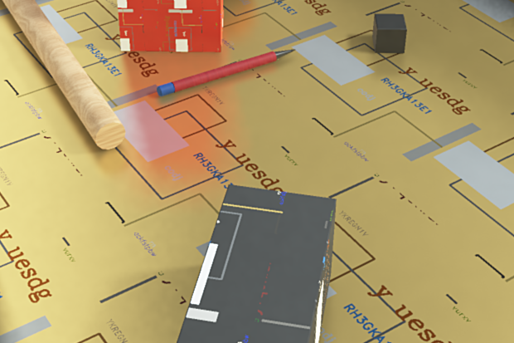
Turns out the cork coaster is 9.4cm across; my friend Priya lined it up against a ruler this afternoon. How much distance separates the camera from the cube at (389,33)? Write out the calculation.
True size ≈ 2.9 cm
Edges: (372, 33), (405, 33)
Apparent size = 405 − 372 = 33 px
Focal length ≈ 1020 px
Depth = focal length × true size / apparent size = 1020 × 2.9 / 33 = 89.6 cm
